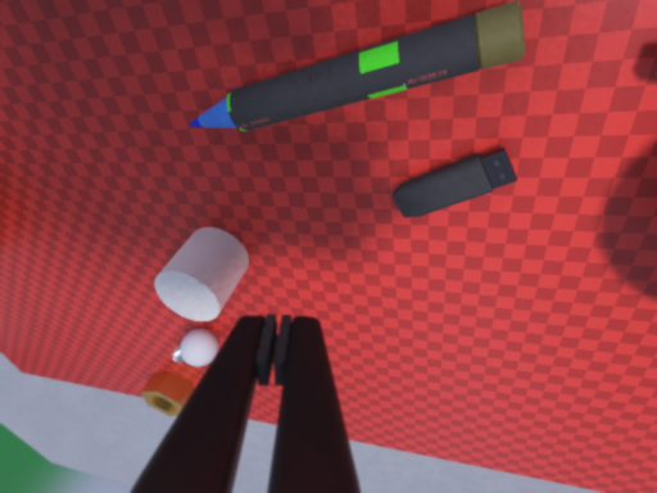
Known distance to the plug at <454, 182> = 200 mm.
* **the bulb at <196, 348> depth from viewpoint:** 350 mm.
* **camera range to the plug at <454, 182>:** 200 mm.
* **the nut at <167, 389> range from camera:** 440 mm.
